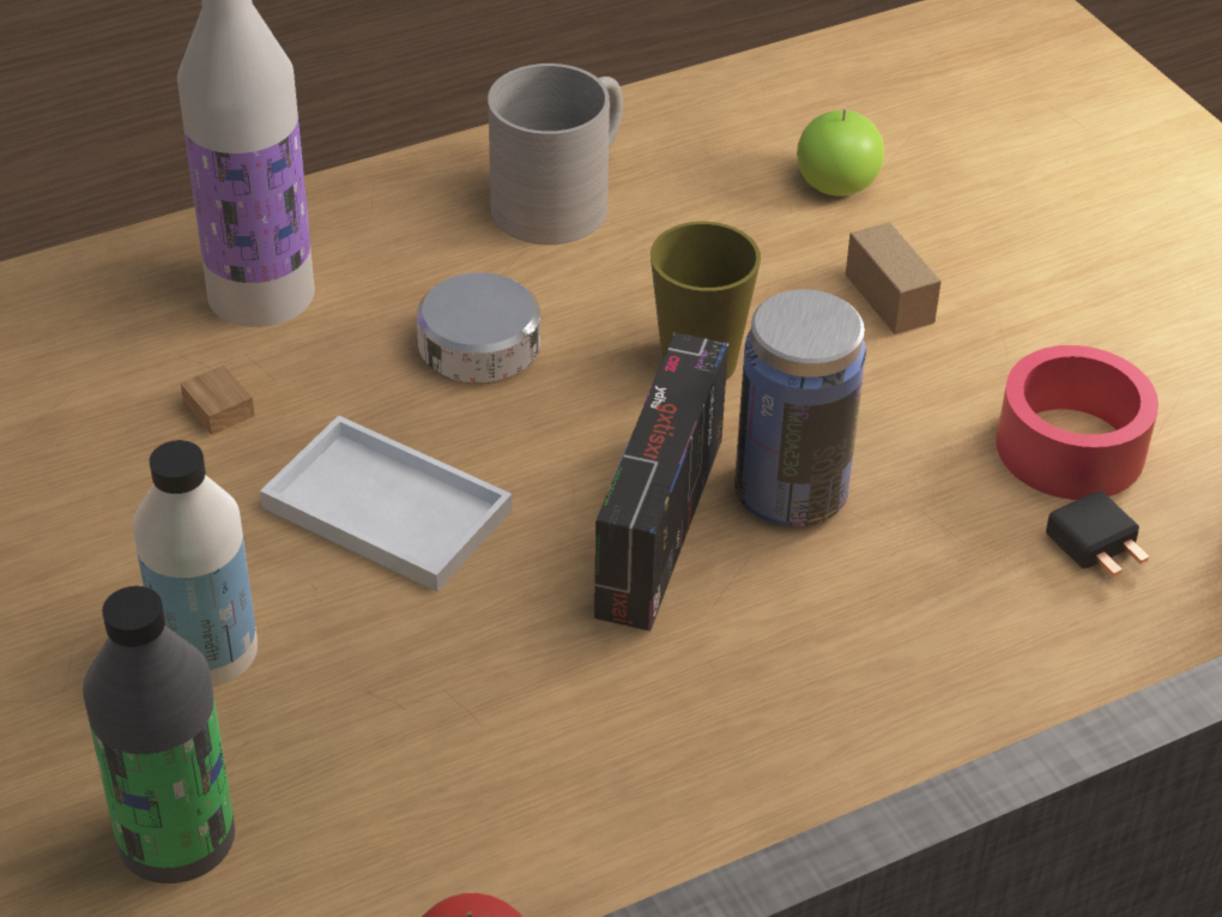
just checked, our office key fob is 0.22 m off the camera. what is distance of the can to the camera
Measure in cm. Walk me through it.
Actual span ≈ 8.3 cm
Edges: (417, 327), (539, 327)
Span in pixels = 539 − 417 = 122 px
Focal length ≈ 2250 px
Distance from the camera = focal length × actual span ÷ span in pixels = 2250 × 8.3 ÷ 122 = 153.1 cm
